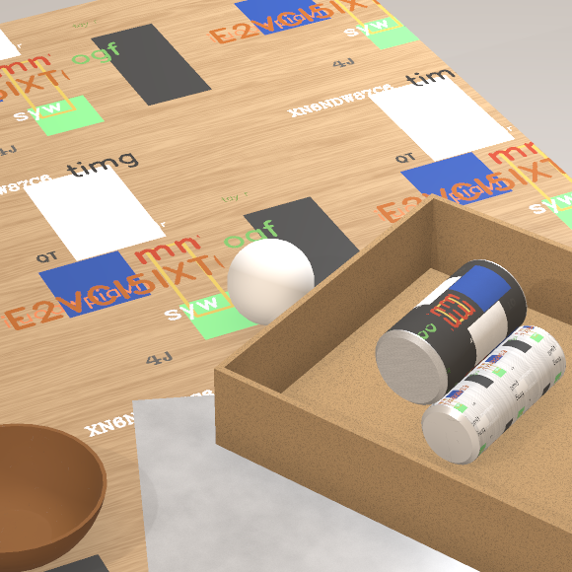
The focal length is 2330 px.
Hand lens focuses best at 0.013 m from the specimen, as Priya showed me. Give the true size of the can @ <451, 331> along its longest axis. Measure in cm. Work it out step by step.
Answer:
Distance from the camera ≈ 180.2 cm
Opposite edges: (389, 387), (512, 275)
Apparent span = √((512 - 389)² + (387 - 275)²) = 166 px
Physical span = distance from the camera · apparent span / focal length = 180.2 · 166 / 2330 = 12.8 cm
